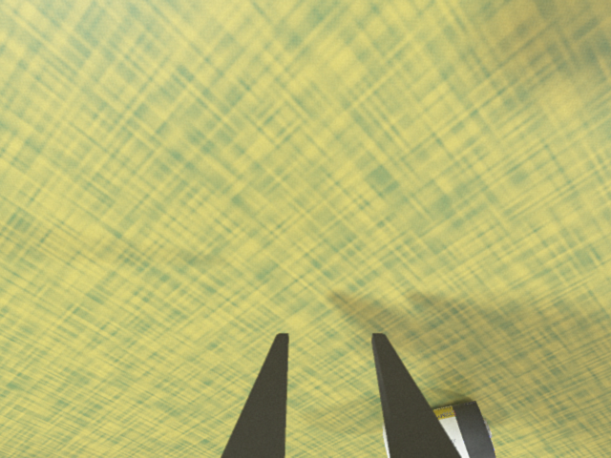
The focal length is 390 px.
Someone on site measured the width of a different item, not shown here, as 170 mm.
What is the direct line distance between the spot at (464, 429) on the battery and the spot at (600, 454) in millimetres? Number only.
117
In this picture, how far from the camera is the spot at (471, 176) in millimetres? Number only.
134
